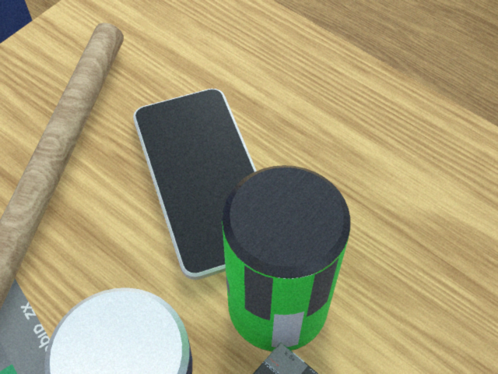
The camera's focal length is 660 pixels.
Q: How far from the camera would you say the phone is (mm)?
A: 484
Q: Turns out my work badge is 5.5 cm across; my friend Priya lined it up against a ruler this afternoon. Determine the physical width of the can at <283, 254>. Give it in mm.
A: 64
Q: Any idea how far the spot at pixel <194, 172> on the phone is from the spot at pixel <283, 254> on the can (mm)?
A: 177
